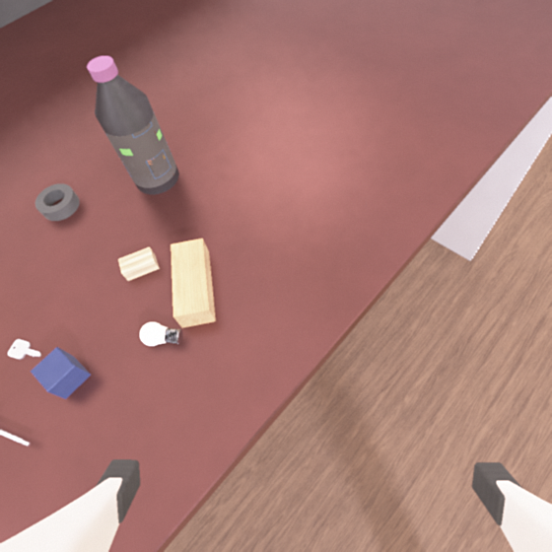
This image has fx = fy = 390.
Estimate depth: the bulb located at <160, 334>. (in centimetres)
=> 44.7 cm
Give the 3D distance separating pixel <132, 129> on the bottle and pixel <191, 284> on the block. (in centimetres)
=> 21.1 cm
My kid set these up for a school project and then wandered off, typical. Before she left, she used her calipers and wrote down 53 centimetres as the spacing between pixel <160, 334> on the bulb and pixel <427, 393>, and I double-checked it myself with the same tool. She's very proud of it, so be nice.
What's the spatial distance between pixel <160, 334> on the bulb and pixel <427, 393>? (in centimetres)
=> 53 cm
